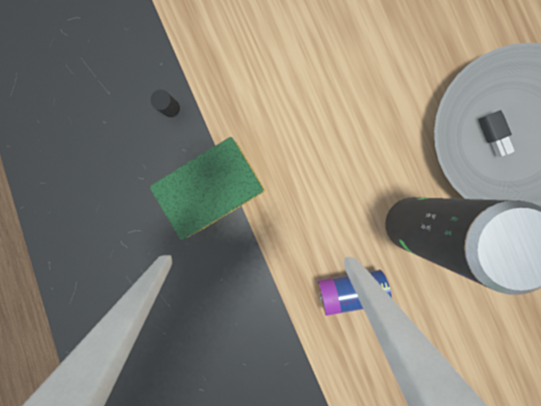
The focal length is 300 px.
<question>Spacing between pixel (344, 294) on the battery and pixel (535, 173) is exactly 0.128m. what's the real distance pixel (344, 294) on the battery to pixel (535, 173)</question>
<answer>0.128m</answer>
